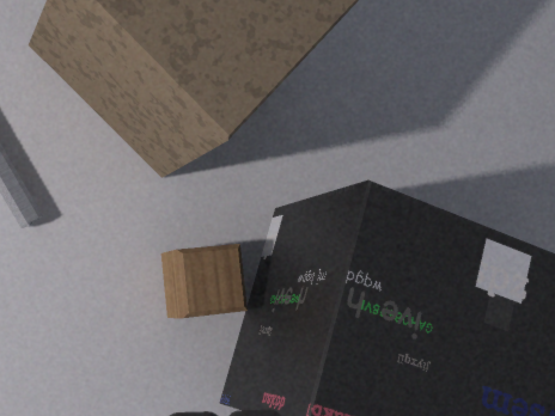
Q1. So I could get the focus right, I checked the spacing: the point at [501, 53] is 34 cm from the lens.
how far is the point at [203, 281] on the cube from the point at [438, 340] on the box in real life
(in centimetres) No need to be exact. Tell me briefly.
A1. I get 7 cm.

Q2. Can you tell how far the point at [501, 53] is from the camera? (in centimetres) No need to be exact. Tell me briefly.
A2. That's given as 34 cm.

